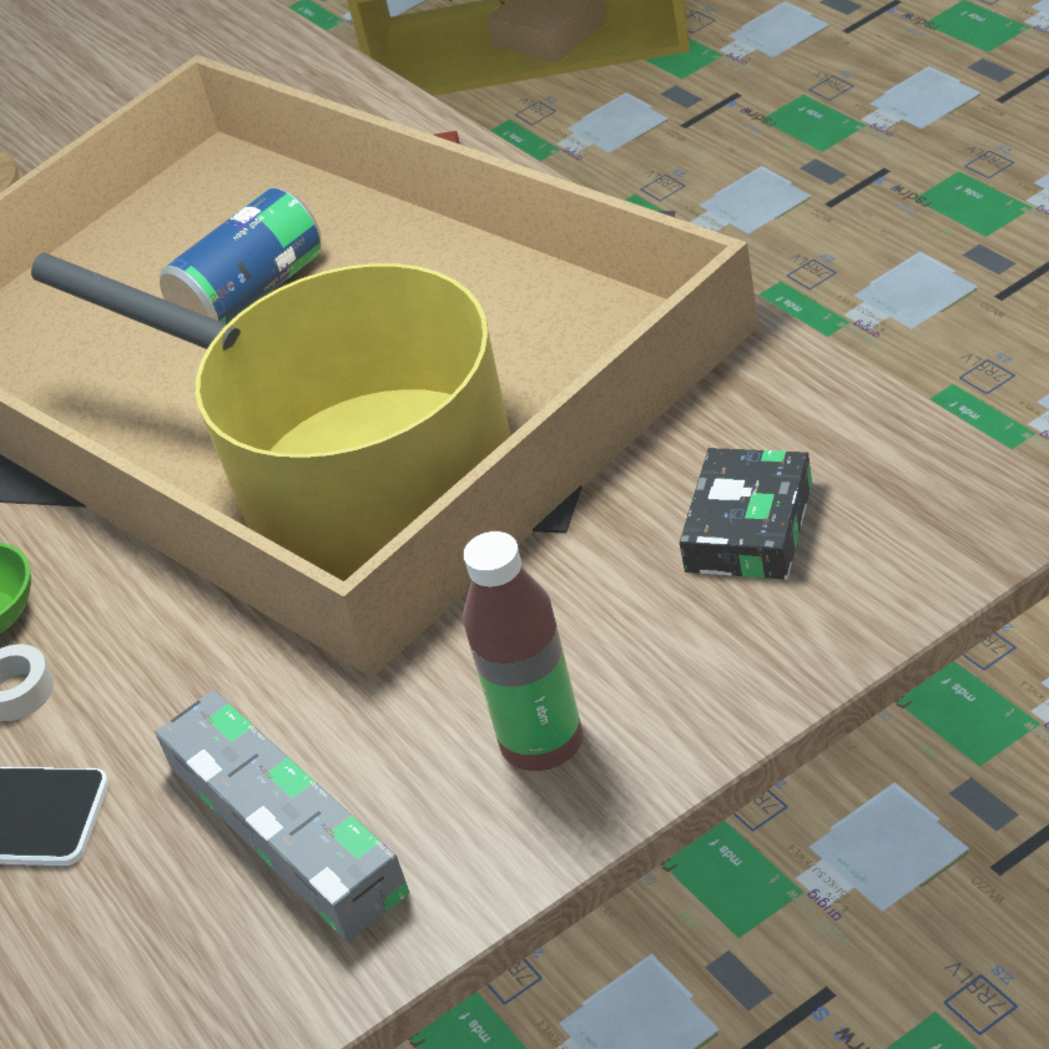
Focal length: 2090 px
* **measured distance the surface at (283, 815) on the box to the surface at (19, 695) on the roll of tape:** 0.24 metres
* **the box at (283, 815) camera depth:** 1.21 metres
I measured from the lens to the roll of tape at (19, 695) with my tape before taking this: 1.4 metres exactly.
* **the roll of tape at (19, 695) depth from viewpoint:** 1.4 metres
